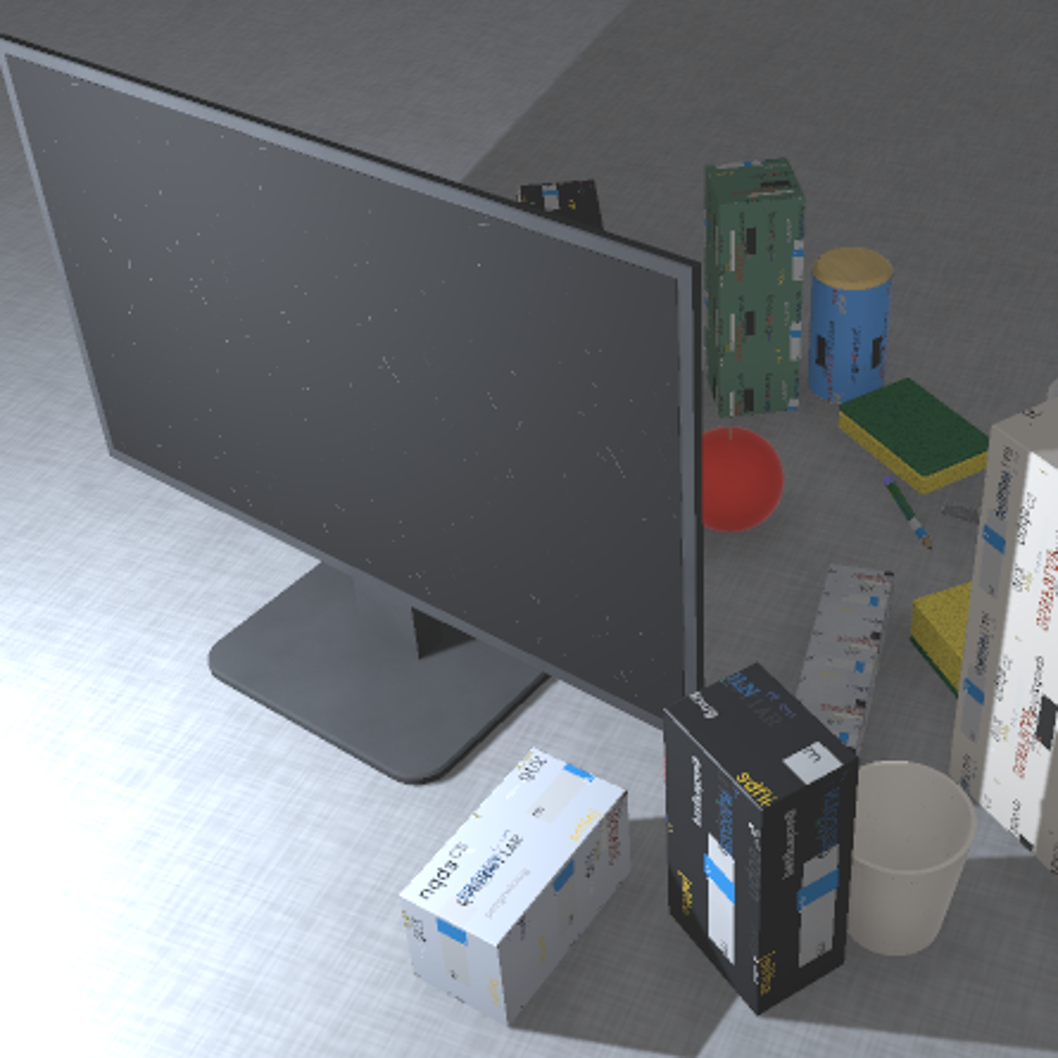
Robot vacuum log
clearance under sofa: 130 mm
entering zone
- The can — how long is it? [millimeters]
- The longest visible dimension of the can is 128 mm.
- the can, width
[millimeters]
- The can measures 63 mm across.
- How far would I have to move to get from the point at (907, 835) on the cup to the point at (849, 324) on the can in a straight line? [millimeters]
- The Euclidean distance from the point at (907, 835) on the cup to the point at (849, 324) on the can measures 505 mm.
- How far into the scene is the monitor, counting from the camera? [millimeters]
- The distance between the lens and the monitor is 1040 mm.
